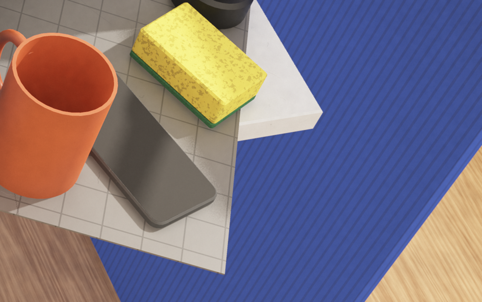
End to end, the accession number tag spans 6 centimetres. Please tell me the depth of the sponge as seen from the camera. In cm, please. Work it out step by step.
True size ~ 11.1 cm
Endpoints: (152, 22), (243, 105)
Size in pixels = sqrt((243 - 152)**2 + (105 - 22)**2) = 123 px
Focal length ~ 1510 px
Depth = focal length * true size / size in pixels = 1510 * 11.1 / 123 = 136.3 cm
